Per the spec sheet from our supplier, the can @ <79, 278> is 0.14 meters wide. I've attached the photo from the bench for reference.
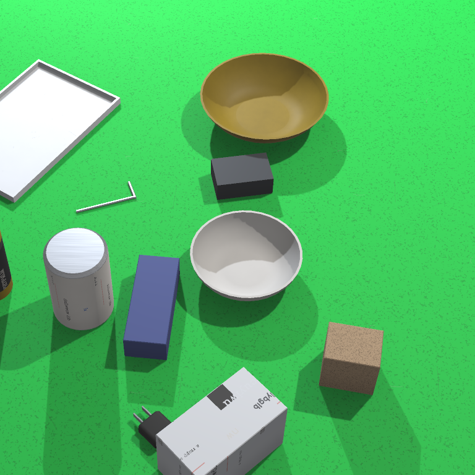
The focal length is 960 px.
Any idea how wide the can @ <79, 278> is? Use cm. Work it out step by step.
Actual span ≈ 14.0 cm, as given
There's nothing to calculate: the width is 14.0 cm.
